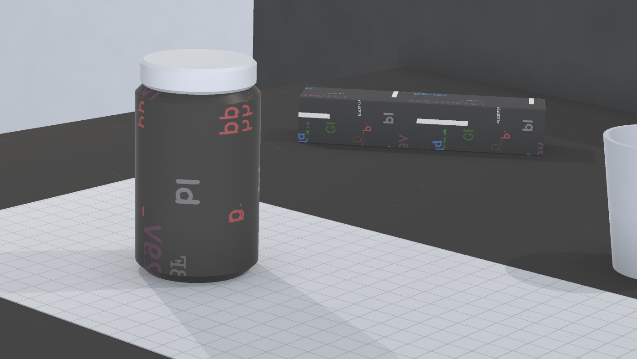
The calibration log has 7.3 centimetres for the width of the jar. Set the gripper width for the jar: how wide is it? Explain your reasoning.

Real size = 7.3 cm (from the question)
There's nothing to calculate: the width is 7.3 cm.
